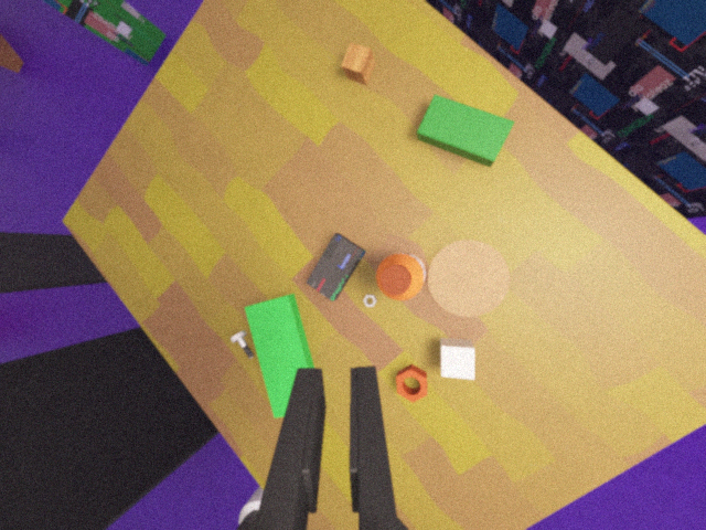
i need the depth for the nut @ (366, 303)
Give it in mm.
about 411 mm
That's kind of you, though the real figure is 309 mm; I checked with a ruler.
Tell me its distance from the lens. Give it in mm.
309 mm
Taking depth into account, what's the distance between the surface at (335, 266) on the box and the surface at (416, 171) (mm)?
about 125 mm
